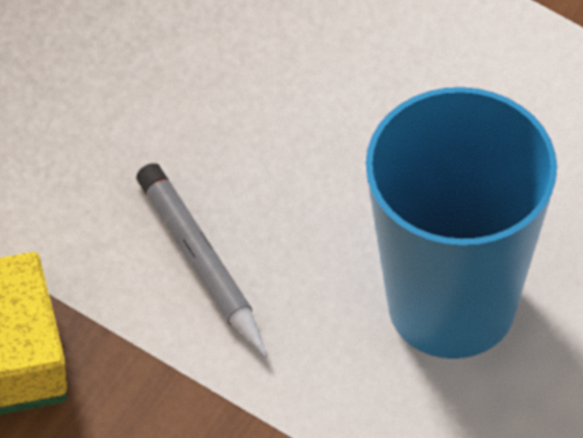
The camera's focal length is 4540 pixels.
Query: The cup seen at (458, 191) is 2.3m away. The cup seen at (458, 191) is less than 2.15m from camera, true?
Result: no
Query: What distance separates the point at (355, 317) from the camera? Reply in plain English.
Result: Depth: 2.32m.
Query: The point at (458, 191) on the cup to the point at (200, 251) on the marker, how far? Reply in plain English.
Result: Straight line: 0.14m.
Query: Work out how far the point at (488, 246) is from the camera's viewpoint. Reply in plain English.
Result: That's 2.2m.
